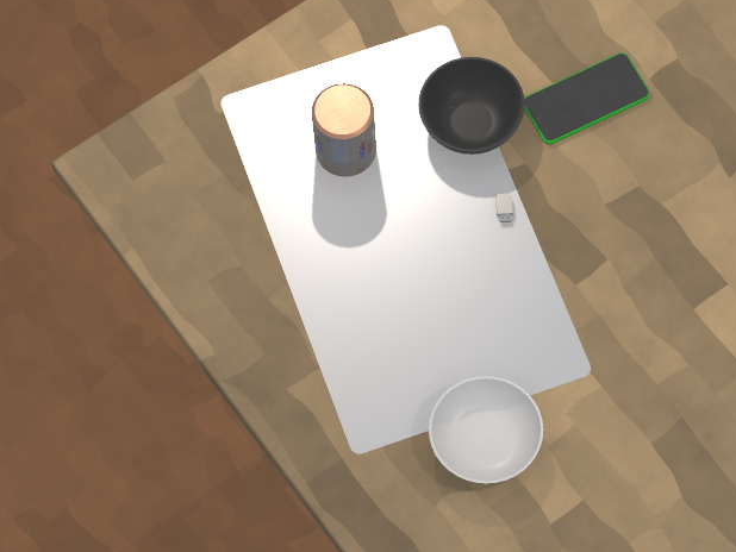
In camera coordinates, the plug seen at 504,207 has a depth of 3.4 m.
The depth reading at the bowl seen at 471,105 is 3.5 m.
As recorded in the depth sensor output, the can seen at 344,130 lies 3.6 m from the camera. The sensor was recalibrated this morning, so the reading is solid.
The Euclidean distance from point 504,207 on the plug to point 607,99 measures 0.2 m.
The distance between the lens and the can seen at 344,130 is 3.6 m.
